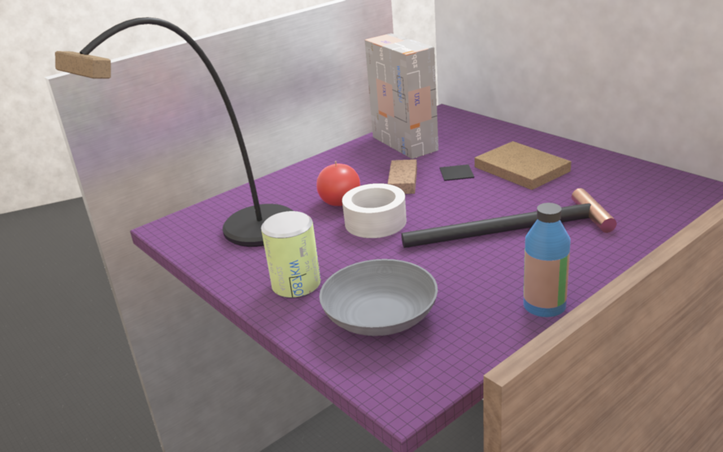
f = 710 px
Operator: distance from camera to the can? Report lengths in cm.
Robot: 99.8
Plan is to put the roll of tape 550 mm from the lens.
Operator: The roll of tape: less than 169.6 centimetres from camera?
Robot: yes
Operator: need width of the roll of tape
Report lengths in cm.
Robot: 10.2
